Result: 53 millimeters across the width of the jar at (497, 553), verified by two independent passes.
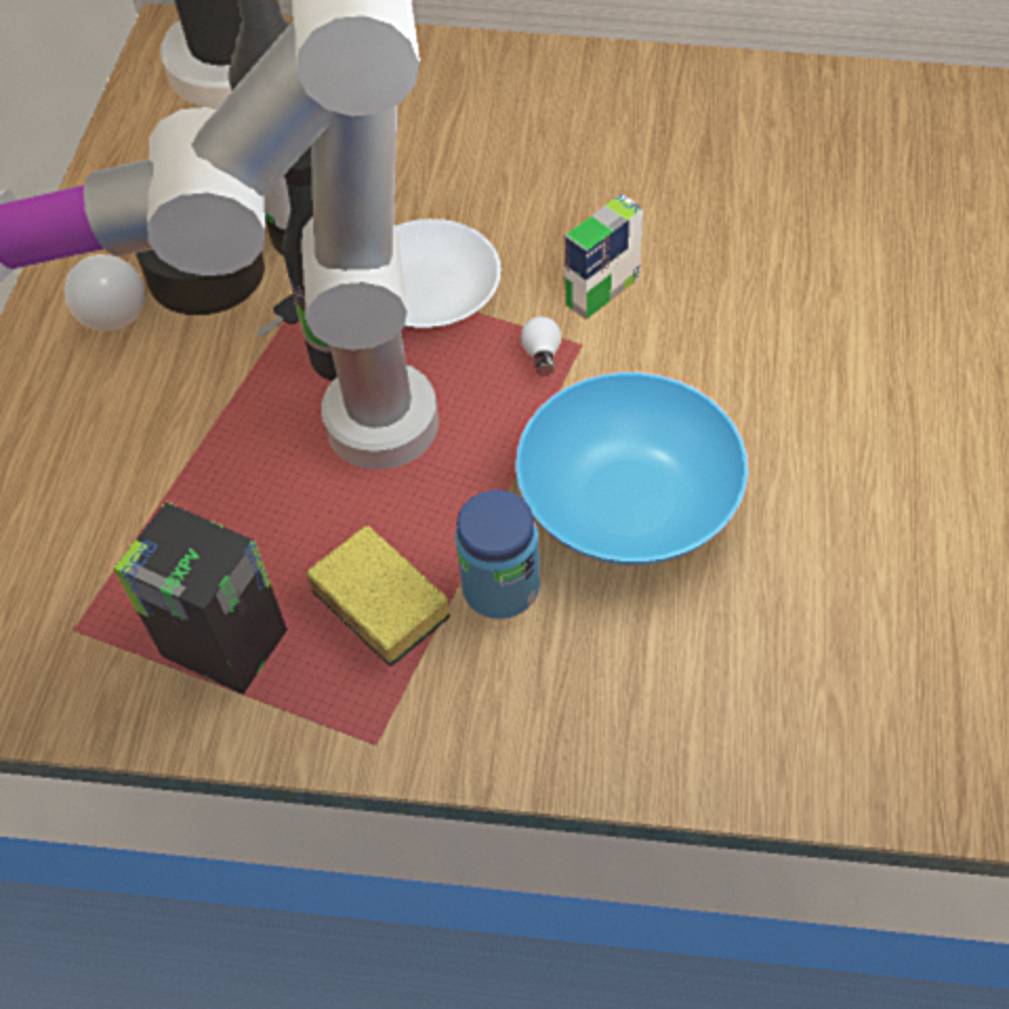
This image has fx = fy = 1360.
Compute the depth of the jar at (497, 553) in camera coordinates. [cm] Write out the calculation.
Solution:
Real size ≈ 5.3 cm (your figure)
Edges: (458, 556), (538, 552)
Size in the image = sqrt((538 - 458)^2 + (556 - 552)^2) = 80 px
Distance from the camera = focal length * real size / size in the image = 1360 * 5.3 / 80 = 90.1 cm
